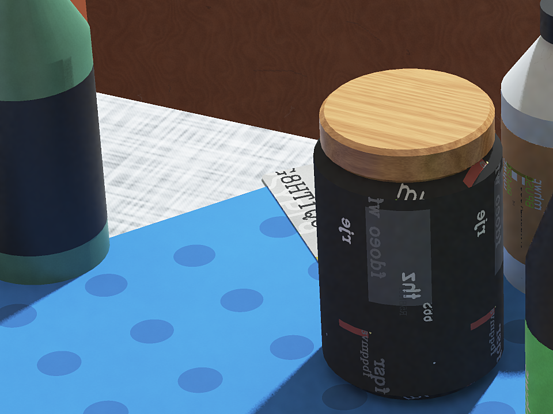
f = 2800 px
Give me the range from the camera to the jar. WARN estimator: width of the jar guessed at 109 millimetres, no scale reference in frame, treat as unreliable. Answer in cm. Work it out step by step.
Actual size ≈ 7.5 cm
Edge pixels: (317, 235), (503, 233)
Size in the image = √((503 - 317)² + (235 - 233)²) = 186 px
Distance from the camera = focal length × actual size / size in the image = 2800 × 7.5 / 186 = 112.9 cm
